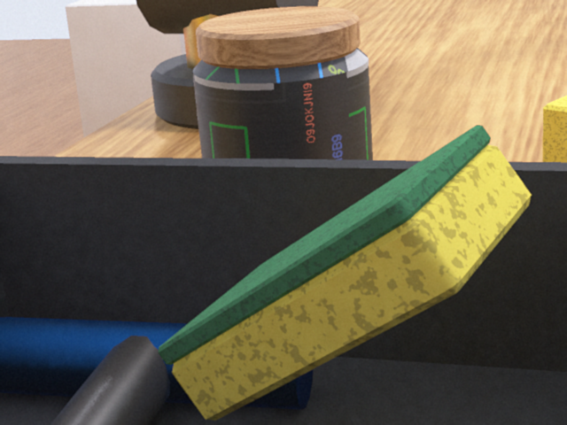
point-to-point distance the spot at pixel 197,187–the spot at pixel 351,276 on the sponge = 12.9 cm
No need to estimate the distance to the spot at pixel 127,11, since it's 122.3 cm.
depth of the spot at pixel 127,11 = 122.3 cm
